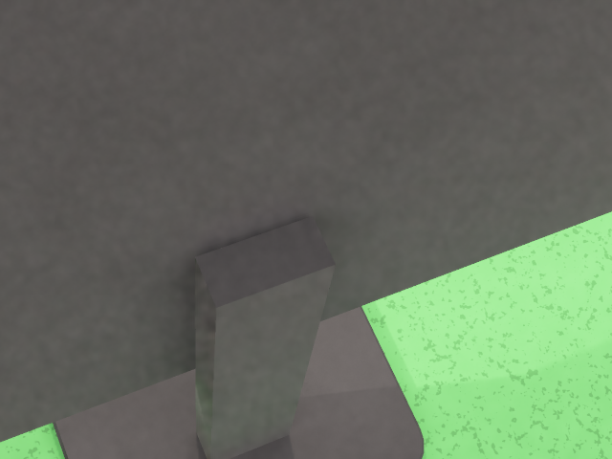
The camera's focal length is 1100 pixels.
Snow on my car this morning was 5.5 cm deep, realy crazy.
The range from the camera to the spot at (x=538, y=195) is 59 cm.
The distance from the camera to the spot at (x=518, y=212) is 60.1 cm.
